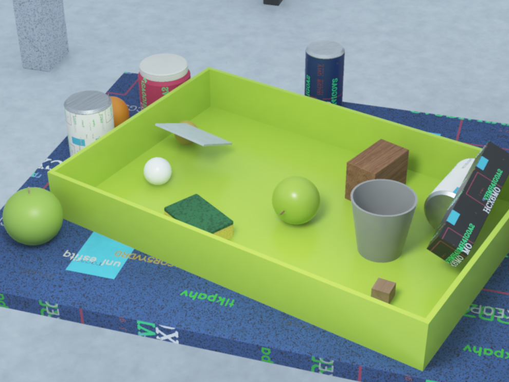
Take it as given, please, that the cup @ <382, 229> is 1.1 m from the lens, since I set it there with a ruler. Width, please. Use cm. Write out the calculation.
Distance from the camera = 110.0 cm (your figure)
Opposite edges: (354, 224), (412, 216)
Size in the image = sqrt((412 - 354)^2 + (224 - 216)^2) = 59 px
Focal length ≈ 970 px
Physical size = distance from the camera * size in the image / focal length = 110.0 * 59 / 970 = 6.7 cm
